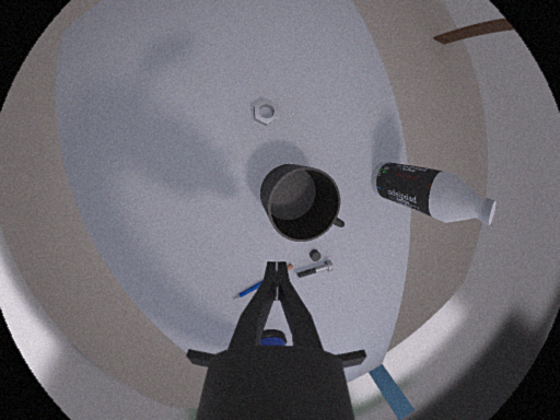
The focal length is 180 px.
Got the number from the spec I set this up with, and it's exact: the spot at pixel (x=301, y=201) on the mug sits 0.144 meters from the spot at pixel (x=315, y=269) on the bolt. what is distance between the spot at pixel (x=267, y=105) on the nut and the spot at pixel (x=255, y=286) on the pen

0.329 meters

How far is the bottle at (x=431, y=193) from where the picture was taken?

0.203 meters

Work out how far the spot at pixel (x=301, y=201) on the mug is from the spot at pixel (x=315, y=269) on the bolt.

0.144 meters

